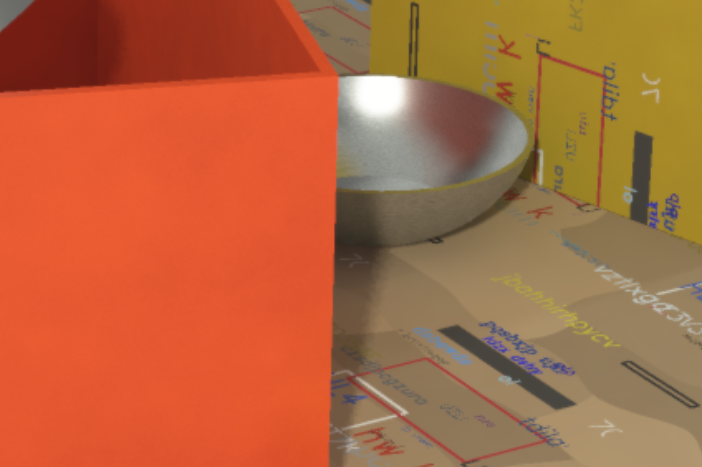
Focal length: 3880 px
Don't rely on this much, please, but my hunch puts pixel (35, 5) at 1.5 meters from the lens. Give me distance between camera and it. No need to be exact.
1.6 meters
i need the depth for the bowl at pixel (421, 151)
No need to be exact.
1.6 meters
